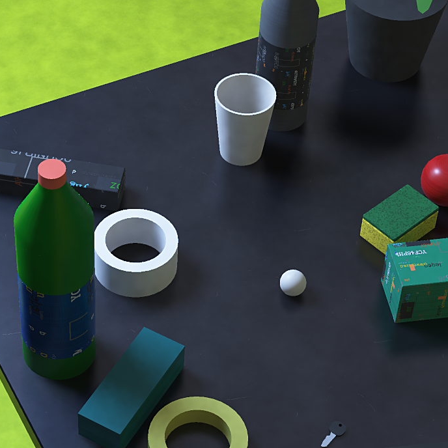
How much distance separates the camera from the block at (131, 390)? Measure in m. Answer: Roughly 1.8 meters.
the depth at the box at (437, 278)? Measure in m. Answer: Roughly 1.9 meters.
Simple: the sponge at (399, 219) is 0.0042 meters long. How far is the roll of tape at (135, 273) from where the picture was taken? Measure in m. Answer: Roughly 1.9 meters.
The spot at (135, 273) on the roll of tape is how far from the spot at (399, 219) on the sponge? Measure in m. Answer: Roughly 0.3 meters.
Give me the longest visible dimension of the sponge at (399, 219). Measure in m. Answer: Roughly 0.1 meters. The 0.0042 meters figure must have the wrong number or unit.
